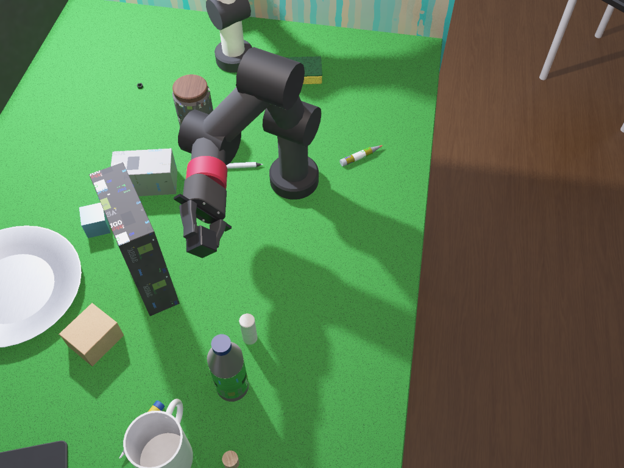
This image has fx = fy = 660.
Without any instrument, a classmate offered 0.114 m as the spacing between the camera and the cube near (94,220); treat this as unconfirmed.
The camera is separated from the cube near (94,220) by 1.294 m.
